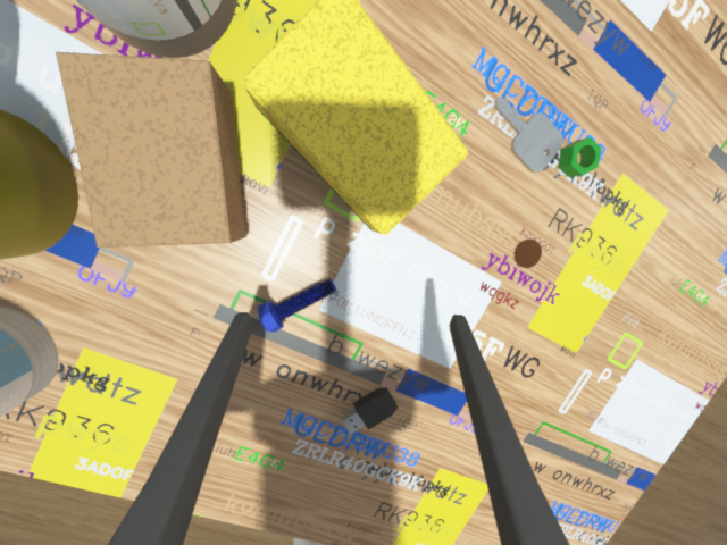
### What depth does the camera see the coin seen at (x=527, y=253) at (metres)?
0.189 metres

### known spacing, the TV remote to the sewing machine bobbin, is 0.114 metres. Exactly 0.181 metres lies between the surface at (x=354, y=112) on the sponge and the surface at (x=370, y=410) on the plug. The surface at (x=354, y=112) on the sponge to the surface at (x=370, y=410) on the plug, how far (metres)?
0.181 metres

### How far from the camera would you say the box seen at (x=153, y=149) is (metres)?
0.124 metres

